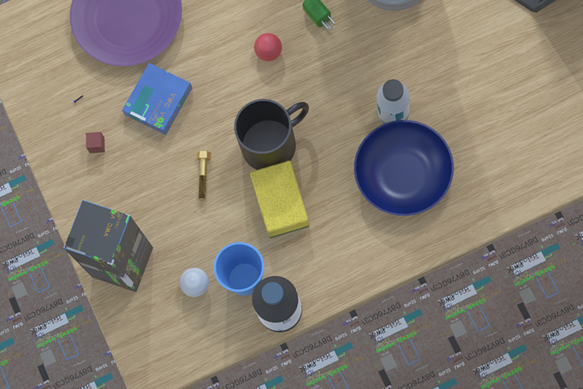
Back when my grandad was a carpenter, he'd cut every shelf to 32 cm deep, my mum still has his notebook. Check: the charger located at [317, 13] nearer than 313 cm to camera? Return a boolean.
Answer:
True
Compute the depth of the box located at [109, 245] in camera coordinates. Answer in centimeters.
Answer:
205 cm.
